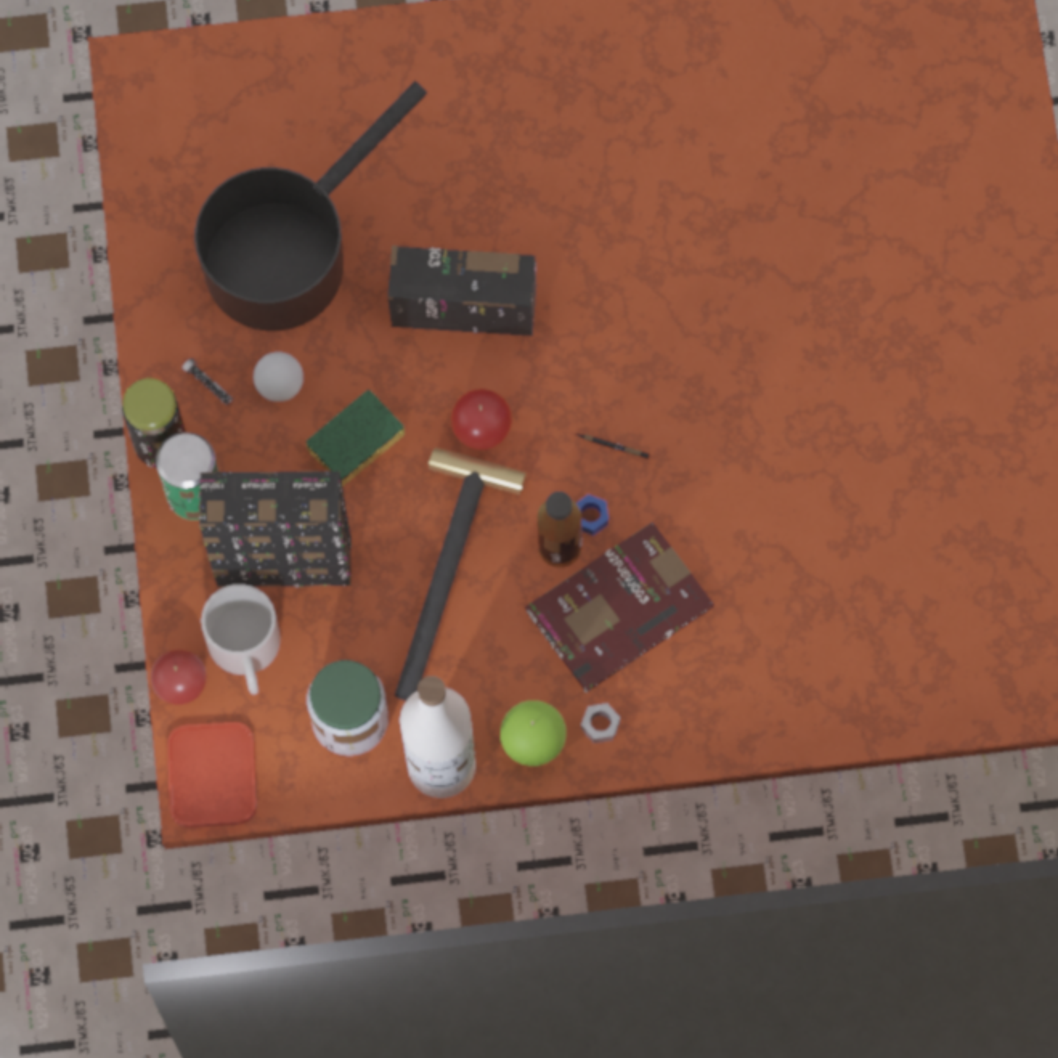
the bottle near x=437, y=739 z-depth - 433cm.
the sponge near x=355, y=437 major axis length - 10cm.
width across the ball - 6cm.
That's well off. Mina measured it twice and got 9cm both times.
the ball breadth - 9cm.
